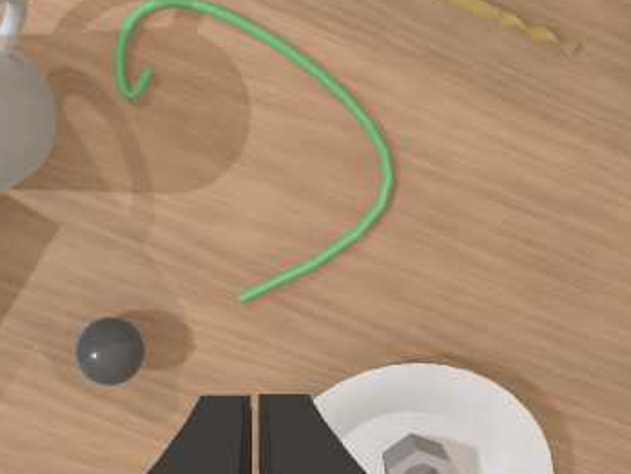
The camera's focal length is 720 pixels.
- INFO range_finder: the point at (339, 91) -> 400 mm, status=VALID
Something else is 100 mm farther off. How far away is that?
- 500 mm.
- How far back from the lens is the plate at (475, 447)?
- 471 mm.
